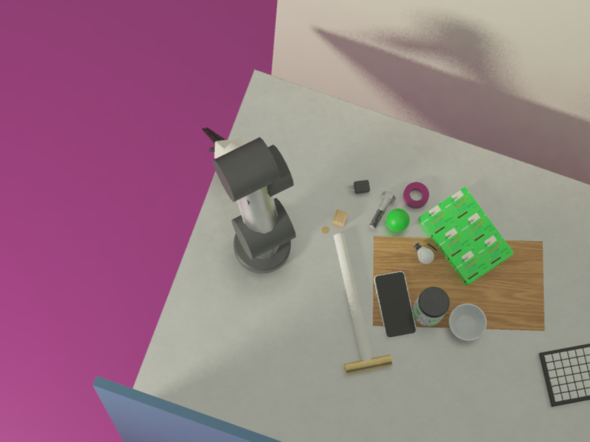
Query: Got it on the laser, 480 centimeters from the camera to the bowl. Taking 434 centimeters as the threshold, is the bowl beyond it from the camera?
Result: yep
